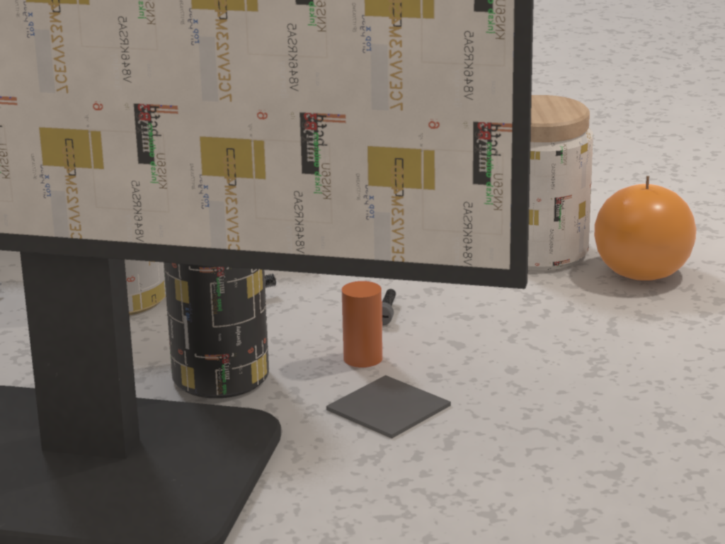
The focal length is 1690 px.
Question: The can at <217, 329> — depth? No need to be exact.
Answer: 43 in, roughly.

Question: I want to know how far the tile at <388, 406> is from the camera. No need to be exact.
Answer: That's 43 in.

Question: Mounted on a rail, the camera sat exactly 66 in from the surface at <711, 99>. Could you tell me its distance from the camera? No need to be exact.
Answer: The depth is 66 in.

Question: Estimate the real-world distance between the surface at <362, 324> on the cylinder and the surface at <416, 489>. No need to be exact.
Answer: It comes to 7 in.

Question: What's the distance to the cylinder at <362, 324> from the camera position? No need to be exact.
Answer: It's 45 in away.

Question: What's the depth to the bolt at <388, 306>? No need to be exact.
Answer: 48 in.

